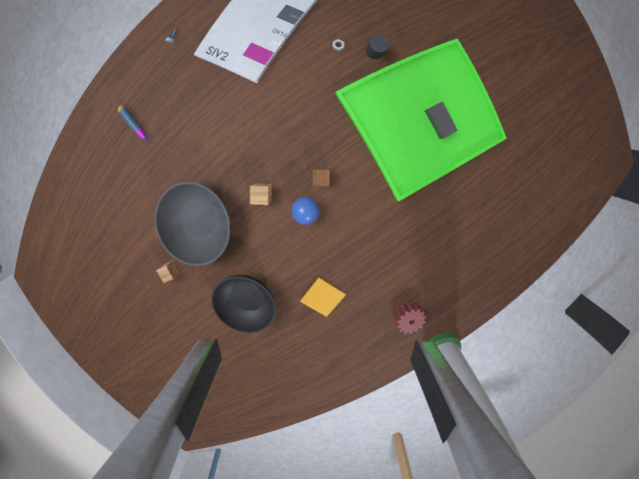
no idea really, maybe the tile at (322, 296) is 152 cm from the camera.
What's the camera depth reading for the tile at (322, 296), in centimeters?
Roughly 44.1 cm.
